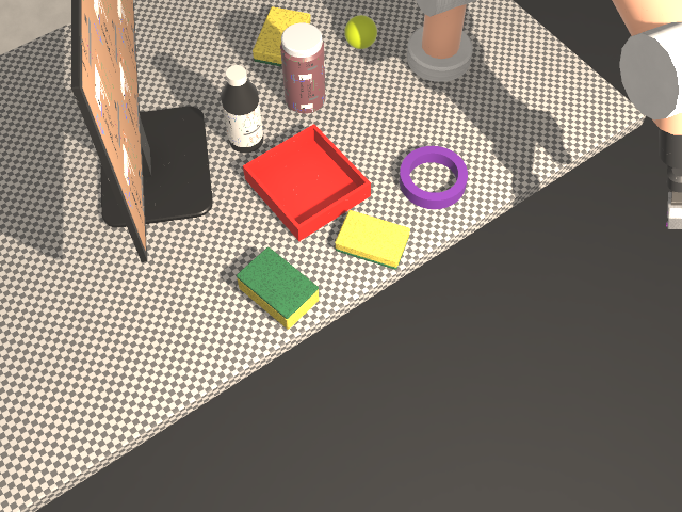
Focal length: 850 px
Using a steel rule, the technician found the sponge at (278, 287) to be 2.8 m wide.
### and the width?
I think there's been a mix-up: it looks like 2.8 inches, not 2.8 m.

